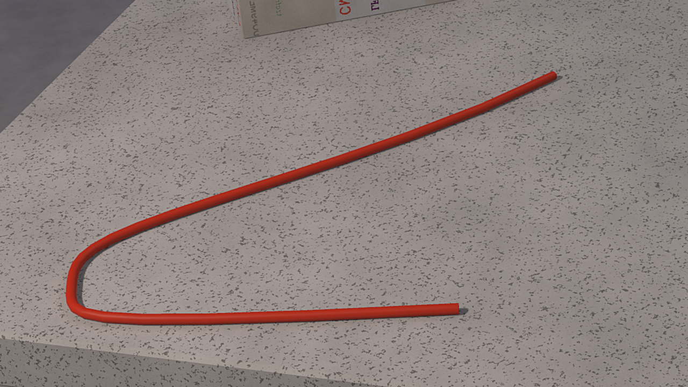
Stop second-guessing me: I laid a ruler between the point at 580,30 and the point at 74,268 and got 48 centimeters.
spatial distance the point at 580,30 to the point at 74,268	48 centimeters.
